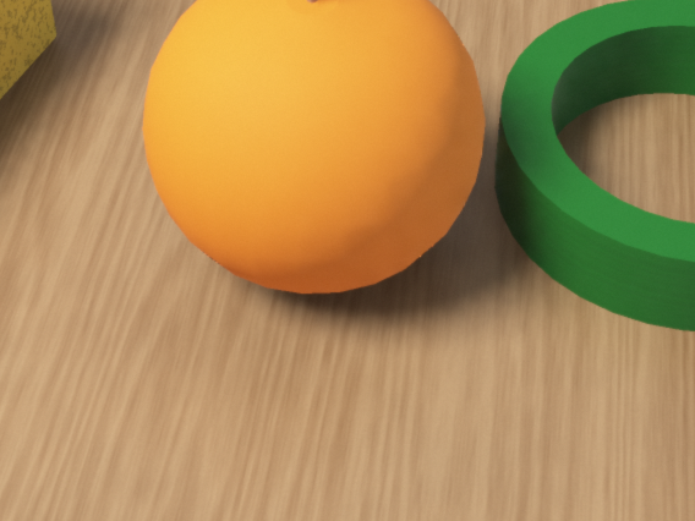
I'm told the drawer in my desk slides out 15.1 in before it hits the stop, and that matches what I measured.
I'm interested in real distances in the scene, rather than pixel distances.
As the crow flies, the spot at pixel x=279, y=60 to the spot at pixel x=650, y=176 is 4.9 in.
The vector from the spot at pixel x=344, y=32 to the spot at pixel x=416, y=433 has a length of 3.6 in.
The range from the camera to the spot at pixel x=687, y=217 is 15.1 in.
